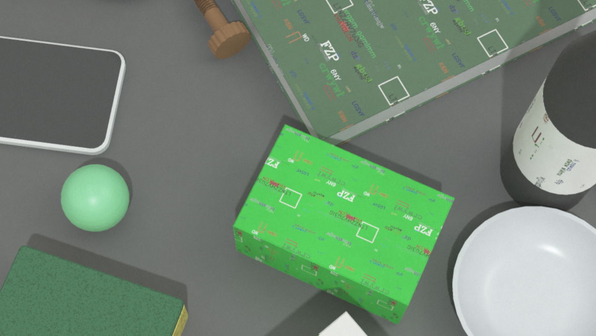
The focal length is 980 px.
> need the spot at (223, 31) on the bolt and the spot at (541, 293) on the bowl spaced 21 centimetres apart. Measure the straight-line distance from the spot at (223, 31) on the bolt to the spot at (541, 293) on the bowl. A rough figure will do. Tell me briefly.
roughly 27 centimetres
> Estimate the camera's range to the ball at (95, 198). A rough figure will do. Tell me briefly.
Approximately 61 centimetres.
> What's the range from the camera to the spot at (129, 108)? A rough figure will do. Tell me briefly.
About 67 centimetres from the camera.
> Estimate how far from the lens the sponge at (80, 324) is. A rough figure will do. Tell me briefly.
It's 58 centimetres away.
